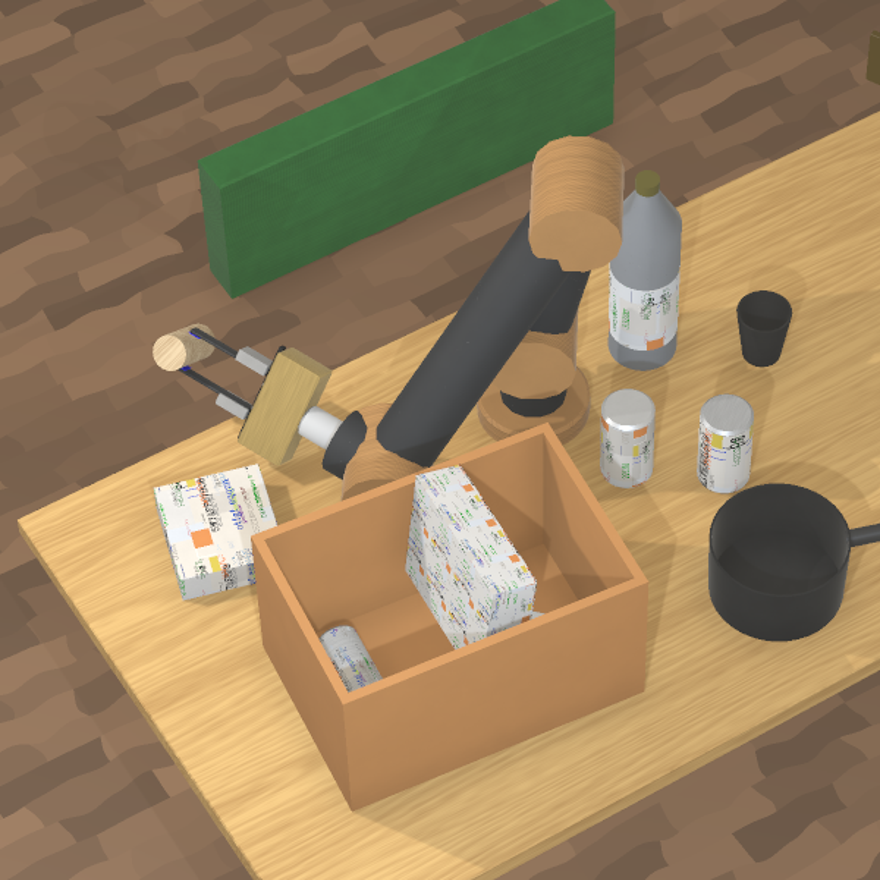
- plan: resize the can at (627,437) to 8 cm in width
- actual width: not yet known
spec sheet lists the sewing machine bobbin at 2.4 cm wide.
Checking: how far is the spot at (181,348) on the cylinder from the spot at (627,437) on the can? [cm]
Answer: 56
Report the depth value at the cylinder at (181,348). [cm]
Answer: 421
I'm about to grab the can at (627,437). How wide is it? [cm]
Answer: 6
